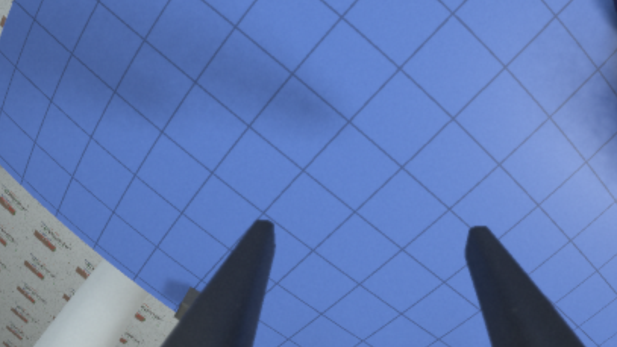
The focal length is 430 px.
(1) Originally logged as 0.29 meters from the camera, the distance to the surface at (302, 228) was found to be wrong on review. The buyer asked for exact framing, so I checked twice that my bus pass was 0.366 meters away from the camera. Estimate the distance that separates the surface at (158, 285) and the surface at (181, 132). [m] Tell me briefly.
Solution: They're about 0.12 meters apart.
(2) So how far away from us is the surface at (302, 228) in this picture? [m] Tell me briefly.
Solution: 0.244 meters, roughly.
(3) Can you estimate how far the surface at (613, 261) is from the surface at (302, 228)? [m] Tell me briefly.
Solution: The distance is about 0.2 meters.
